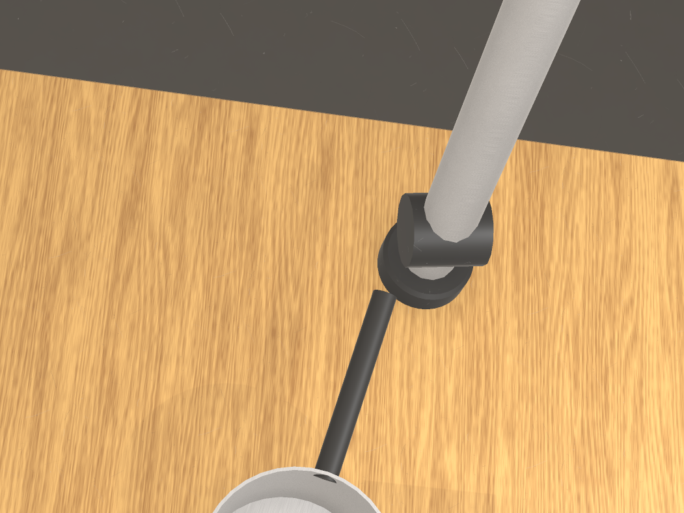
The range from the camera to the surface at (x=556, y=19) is 1121 mm.
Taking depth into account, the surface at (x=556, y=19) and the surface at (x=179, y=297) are 504 mm apart.
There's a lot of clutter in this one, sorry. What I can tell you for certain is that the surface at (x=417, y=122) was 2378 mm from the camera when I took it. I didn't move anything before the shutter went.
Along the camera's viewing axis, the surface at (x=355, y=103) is 2372 mm out.
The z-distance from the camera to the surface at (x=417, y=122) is 2378 mm.
